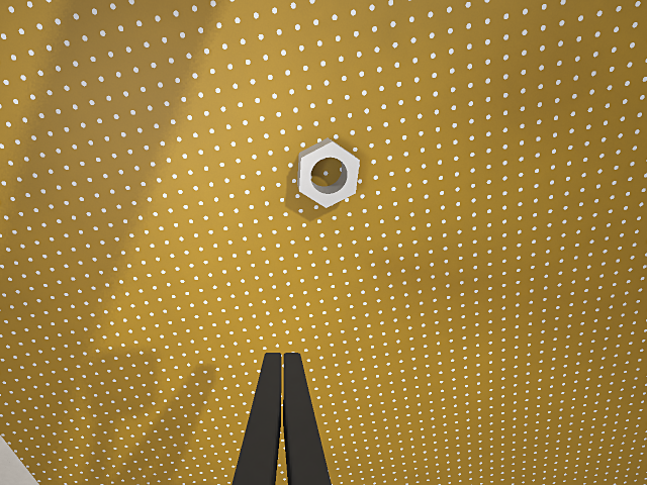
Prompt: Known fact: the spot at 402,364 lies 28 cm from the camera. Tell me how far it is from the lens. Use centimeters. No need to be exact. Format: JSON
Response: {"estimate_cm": 28}

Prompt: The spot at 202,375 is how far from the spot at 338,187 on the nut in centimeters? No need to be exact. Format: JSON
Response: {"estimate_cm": 17}

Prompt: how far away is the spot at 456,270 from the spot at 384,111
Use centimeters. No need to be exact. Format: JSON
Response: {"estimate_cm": 12}

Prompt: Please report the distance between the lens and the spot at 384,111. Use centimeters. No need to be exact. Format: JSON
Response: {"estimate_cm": 21}

